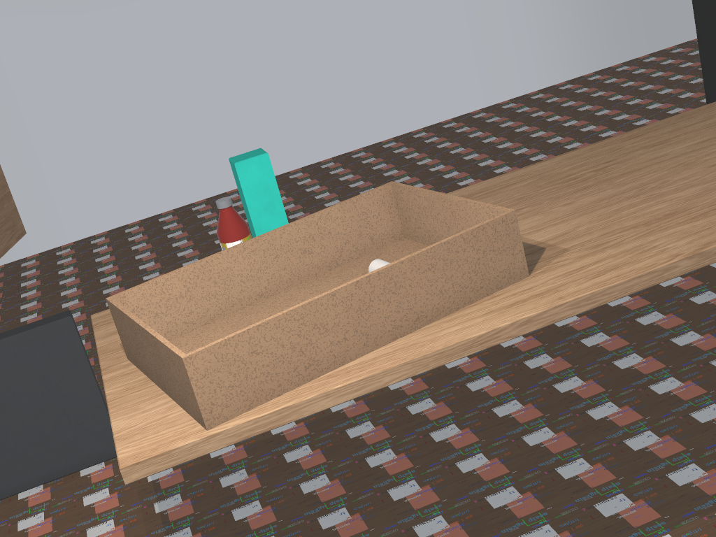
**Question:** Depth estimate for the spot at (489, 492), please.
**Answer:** approx. 8.9 feet

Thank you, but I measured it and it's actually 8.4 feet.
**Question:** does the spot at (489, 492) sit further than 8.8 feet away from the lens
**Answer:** no

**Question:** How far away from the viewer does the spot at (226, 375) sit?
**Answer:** approx. 4.8 feet

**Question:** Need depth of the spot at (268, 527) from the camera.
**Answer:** approx. 8.7 feet

